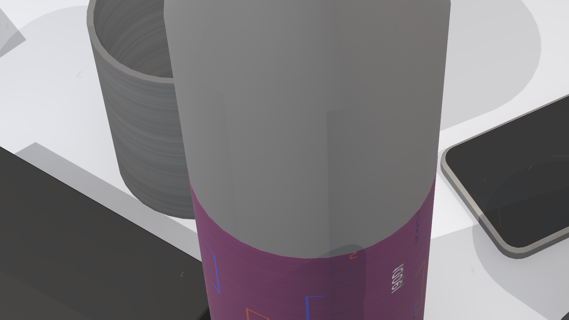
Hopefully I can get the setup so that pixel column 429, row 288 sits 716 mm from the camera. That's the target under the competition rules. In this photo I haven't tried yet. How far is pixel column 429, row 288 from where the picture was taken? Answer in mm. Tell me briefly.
Maybe 627 mm.
